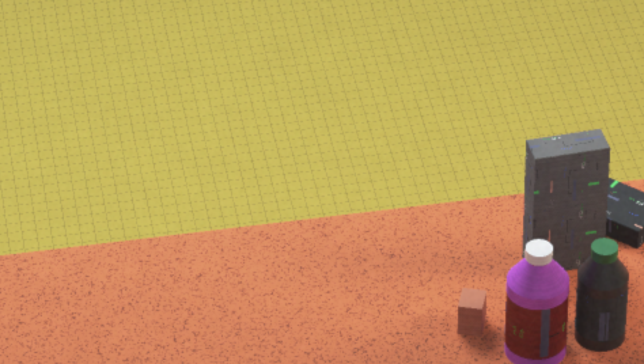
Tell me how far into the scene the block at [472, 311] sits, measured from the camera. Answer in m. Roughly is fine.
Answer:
The block at [472, 311] sits about 3.3 m away.
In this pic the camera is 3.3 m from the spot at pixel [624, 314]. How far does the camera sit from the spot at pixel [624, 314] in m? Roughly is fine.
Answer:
The depth is 3.3 m.
